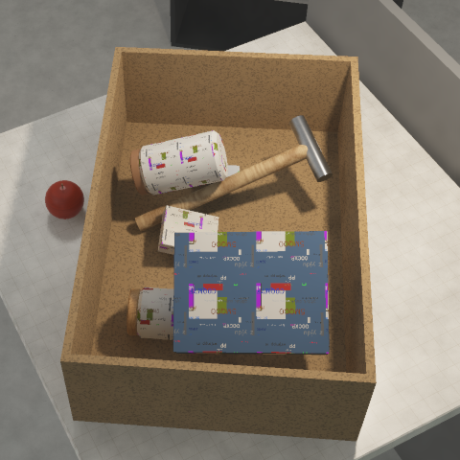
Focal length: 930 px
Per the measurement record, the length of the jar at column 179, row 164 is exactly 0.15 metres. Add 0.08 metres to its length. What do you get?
That would be 0.23 metres.
